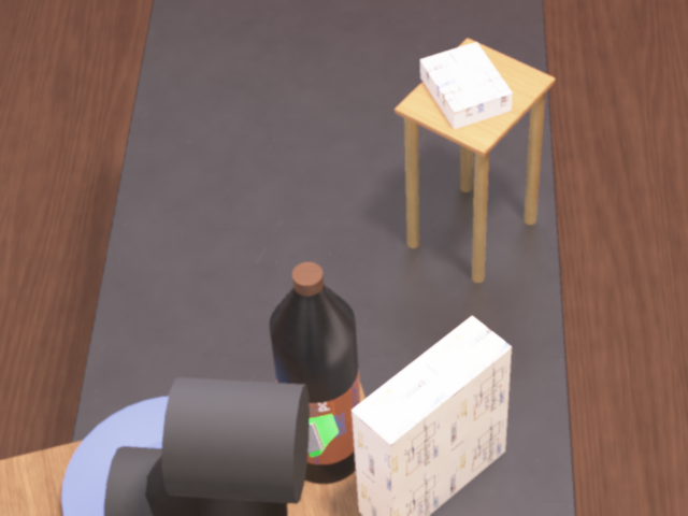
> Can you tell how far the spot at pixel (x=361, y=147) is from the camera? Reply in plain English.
Its depth is about 2070 mm.
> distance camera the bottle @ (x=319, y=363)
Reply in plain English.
1563 mm or so.
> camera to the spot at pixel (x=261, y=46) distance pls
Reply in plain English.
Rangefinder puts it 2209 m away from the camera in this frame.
That 2209 m doesn't fit this picture. I'd estimate 2209 mm.
